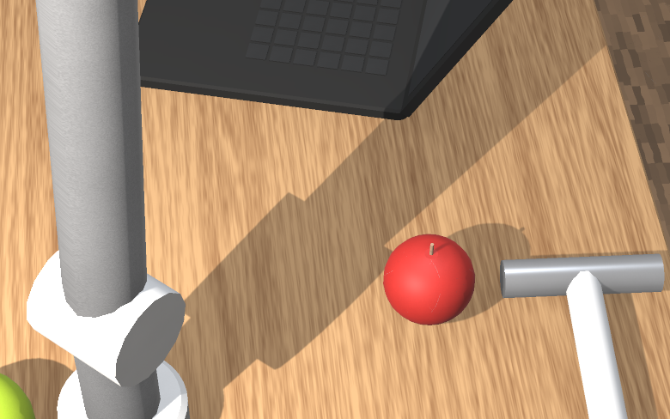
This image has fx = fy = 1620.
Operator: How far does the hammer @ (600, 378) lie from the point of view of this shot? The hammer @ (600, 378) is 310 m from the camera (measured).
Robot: It looks closer to 1.069 m, so I'd double-check that 310 m.
